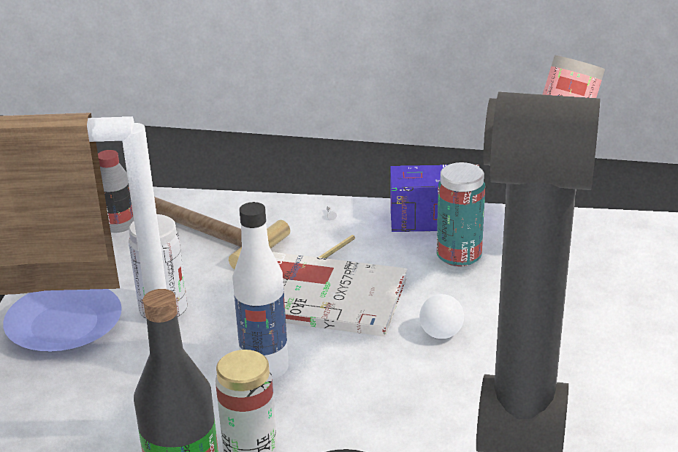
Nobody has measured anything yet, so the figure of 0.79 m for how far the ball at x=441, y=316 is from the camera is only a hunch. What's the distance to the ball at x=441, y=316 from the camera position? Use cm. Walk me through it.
Physical span ≈ 5.5 cm
Edges: (419, 316), (463, 316)
Span in pixels = 463 - 419 = 44 px
Focal length ≈ 1170 px
Depth = focal length · physical span / span in pixels = 1170 · 5.5 / 44 = 146.2 cm
